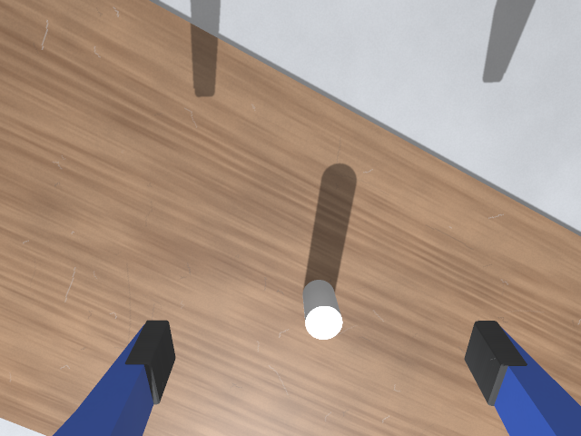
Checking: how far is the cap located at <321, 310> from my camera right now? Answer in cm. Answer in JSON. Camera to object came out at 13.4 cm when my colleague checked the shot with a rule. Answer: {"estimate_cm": 13.4}
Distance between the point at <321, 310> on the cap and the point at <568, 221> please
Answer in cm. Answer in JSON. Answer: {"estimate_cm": 11}
